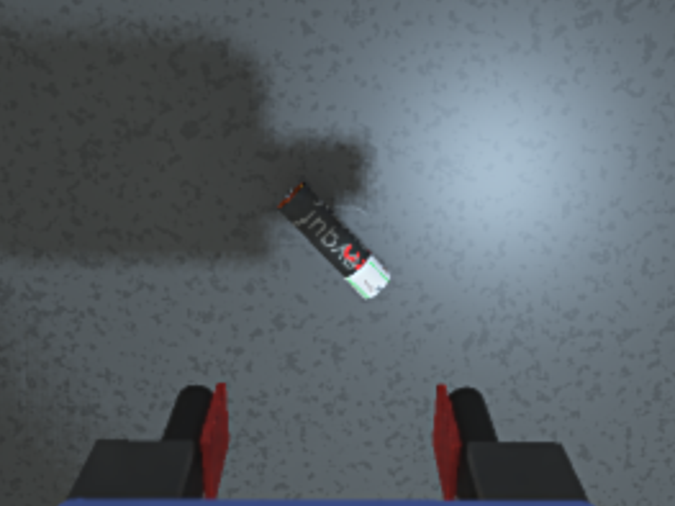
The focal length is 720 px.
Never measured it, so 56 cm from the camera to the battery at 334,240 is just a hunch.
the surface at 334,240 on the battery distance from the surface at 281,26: 8 cm
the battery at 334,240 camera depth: 28 cm
